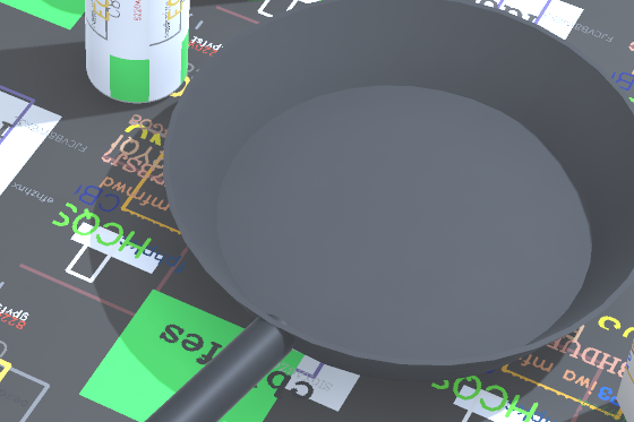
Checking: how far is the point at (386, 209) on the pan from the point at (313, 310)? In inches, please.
3 inches

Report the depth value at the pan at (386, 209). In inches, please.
43.5 inches

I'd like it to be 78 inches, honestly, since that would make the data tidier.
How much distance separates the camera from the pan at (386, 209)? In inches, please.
43.5 inches

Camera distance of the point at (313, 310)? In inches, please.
41.7 inches

